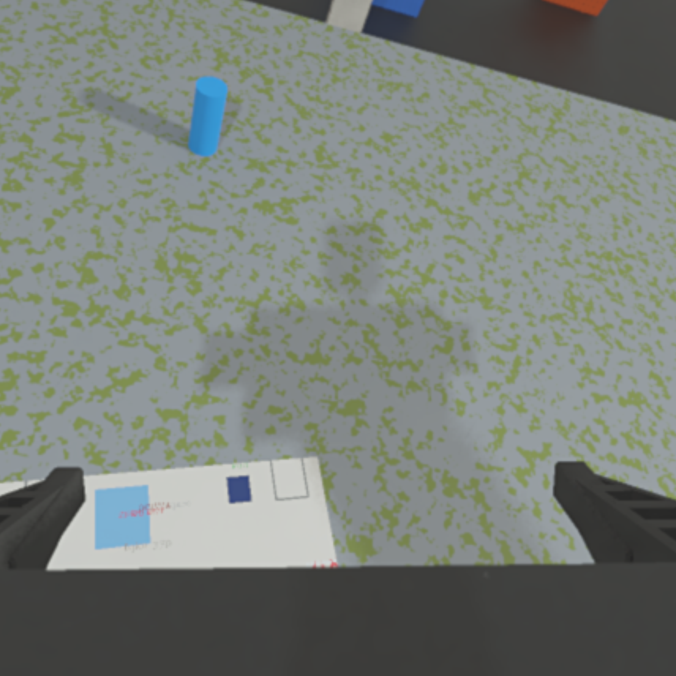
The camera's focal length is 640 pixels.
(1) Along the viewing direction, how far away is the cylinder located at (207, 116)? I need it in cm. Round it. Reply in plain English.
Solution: Its depth is about 47 cm.
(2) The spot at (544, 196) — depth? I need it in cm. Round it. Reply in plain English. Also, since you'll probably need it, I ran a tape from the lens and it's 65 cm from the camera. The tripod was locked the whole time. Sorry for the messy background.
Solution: The depth is 65 cm.
